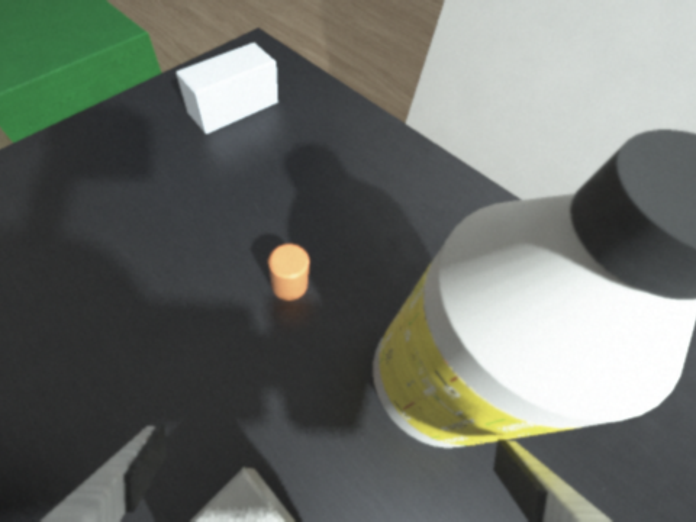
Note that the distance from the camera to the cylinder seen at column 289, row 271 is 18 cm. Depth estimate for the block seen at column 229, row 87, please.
24.3 cm

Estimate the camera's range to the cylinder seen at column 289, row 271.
18 cm

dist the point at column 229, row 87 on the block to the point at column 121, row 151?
8.6 cm

